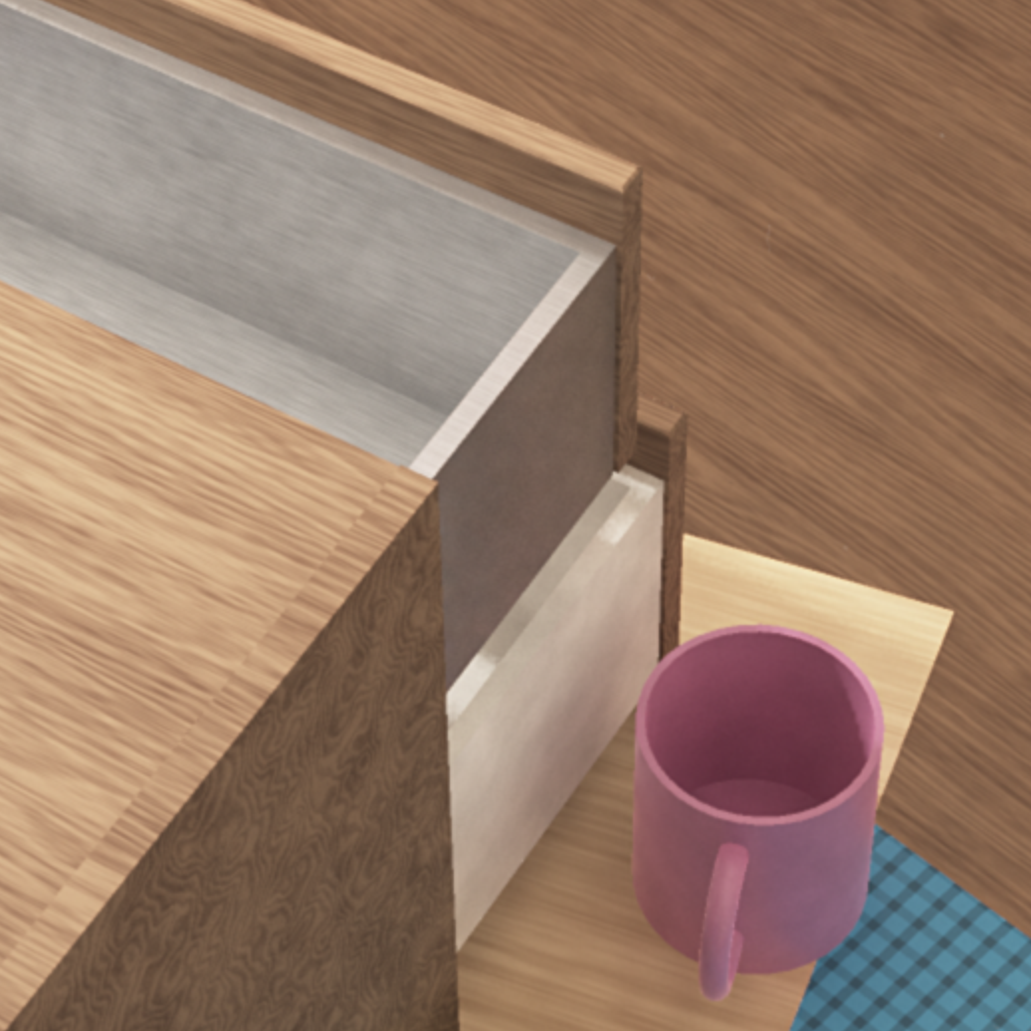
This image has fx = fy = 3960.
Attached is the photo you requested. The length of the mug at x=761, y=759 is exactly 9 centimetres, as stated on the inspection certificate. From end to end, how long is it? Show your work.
True span = 9.0 cm (your figure)
So the length is 9.0 cm.
